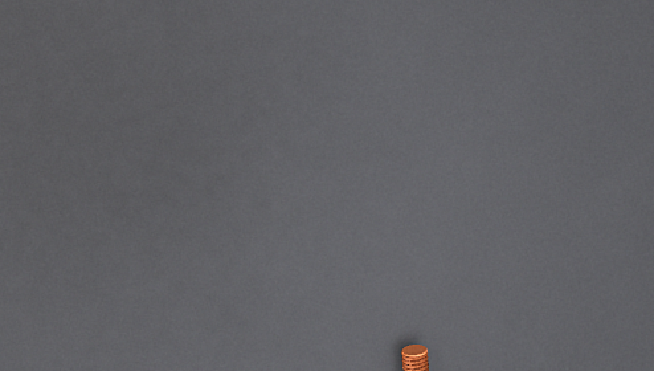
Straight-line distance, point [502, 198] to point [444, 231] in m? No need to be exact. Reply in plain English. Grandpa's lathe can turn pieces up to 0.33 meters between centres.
Close to 0.06 meters.
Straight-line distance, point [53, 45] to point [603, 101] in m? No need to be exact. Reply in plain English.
approx 0.39 meters
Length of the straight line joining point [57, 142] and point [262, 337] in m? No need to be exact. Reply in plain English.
That's roughly 0.17 meters.
